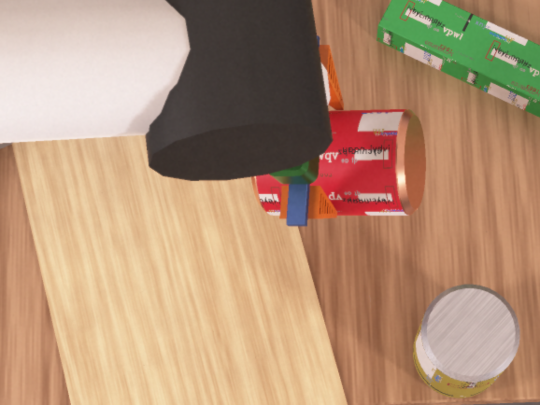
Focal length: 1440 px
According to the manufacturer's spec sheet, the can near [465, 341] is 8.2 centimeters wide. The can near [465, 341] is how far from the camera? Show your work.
Physical span ≈ 8.2 cm (your figure)
Opposite edges: (422, 320), (509, 363)
Apparent span = √((509 - 422)² + (363 - 320)²) = 97 px
Depth = focal length × physical span / apparent span = 1440 × 8.2 / 97 = 121.7 cm
